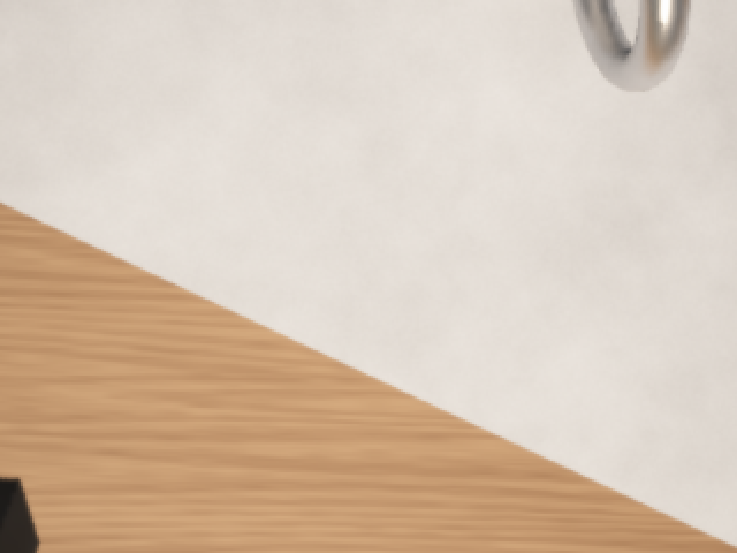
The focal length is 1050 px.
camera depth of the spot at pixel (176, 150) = 28.8 centimetres.
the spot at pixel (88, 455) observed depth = 30.1 centimetres.
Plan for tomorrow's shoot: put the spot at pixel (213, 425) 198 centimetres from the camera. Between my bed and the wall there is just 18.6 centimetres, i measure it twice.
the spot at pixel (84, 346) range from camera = 29.7 centimetres.
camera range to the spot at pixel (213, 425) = 30 centimetres.
